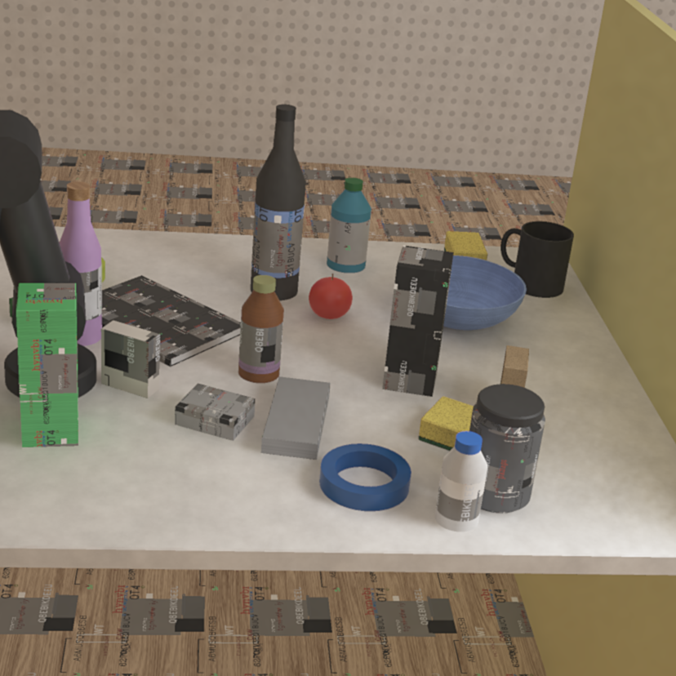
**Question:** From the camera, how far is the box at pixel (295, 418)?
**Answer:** About 1.59 m

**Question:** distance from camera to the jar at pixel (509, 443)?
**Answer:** About 1.43 m

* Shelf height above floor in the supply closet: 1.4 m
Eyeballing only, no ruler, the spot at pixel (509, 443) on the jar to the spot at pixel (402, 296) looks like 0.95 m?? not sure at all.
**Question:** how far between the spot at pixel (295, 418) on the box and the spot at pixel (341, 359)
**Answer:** About 0.22 m

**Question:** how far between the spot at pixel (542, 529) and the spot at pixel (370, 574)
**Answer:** About 1.01 m

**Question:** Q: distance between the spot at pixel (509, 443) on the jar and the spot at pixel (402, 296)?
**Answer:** About 0.31 m

